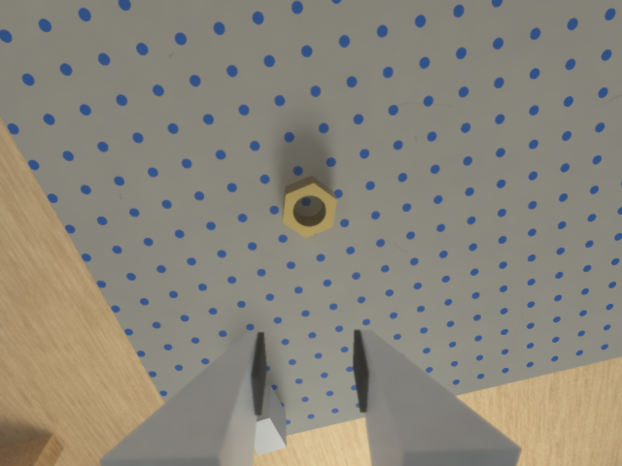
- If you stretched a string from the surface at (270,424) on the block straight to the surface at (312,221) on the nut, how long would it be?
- Approx. 0.16 metres
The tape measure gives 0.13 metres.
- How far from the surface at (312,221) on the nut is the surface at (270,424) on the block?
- 0.13 metres
